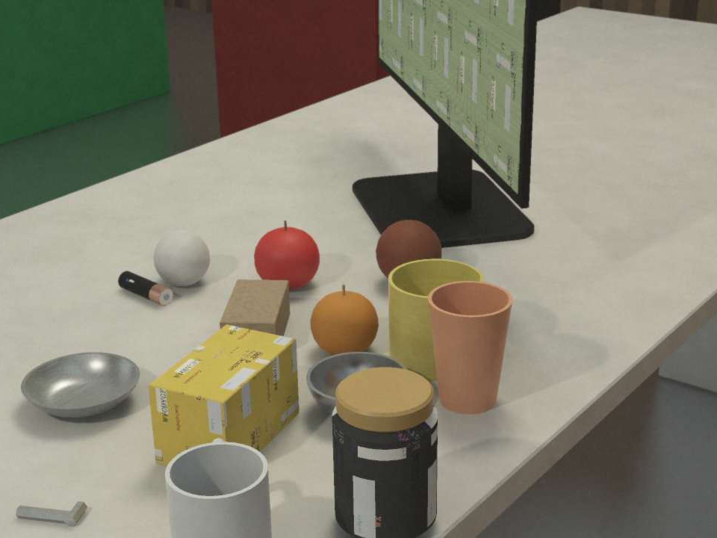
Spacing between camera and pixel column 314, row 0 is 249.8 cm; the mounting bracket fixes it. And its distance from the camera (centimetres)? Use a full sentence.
Pixel column 314, row 0 sits 249.8 cm from the camera.
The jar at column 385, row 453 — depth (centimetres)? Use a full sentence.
The camera sees the jar at column 385, row 453 at a depth of 77.5 cm.
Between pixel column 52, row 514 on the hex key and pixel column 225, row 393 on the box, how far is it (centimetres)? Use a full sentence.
In the real scene, pixel column 225, row 393 on the box and pixel column 52, row 514 on the hex key are separated by 14.3 cm, point to point.
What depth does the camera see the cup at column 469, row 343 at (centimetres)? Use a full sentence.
The depth of the cup at column 469, row 343 is 92.8 cm.
